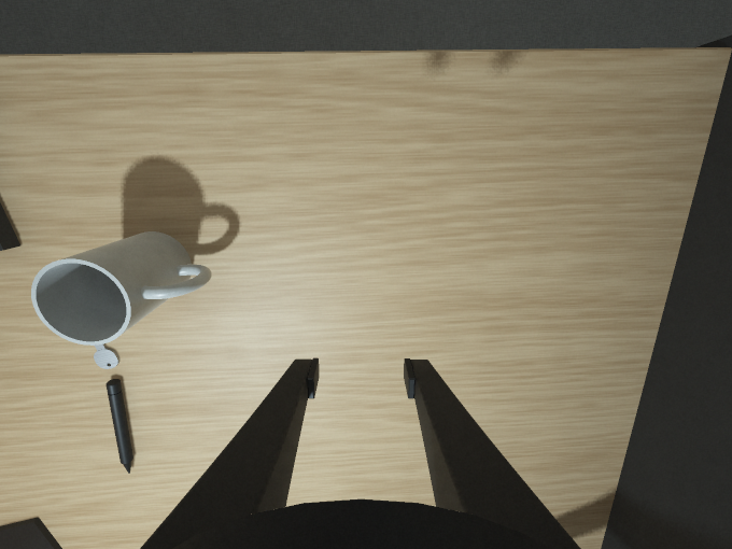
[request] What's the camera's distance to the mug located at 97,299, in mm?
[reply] 286
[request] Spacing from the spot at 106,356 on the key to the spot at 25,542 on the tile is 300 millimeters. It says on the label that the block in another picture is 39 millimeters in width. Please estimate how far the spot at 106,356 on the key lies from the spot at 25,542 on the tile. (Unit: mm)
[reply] 300
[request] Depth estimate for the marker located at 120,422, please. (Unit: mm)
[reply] 376
